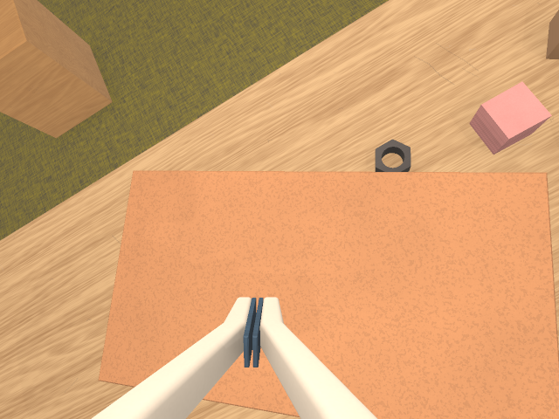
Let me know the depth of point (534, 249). Around 0.167 m
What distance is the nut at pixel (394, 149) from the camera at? Around 0.274 m
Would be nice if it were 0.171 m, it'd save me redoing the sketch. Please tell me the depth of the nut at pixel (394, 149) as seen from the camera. Around 0.274 m
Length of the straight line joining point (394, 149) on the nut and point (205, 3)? Around 1.465 m
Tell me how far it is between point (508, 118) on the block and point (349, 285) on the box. Around 0.164 m
